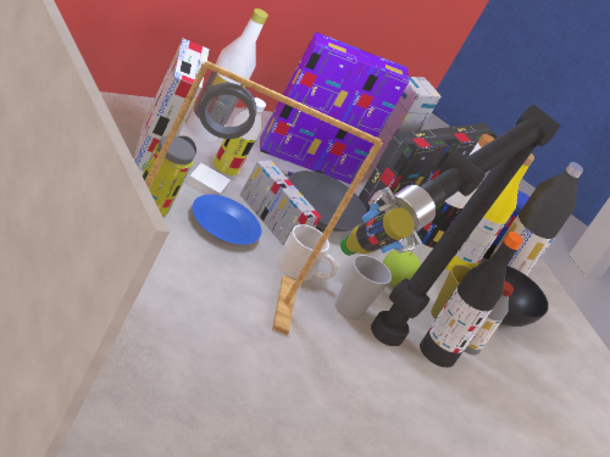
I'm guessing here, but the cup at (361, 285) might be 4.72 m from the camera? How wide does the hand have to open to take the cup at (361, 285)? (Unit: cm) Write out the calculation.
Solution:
Distance from the camera ≈ 276.5 cm
Opposite edges: (346, 275), (374, 299)
Apparent size = √((374 - 346)² + (299 - 275)²) = 37 px
Focal length ≈ 1490 px
True size = distance from the camera · apparent size / focal length = 276.5 · 37 / 1490 = 6.9 cm
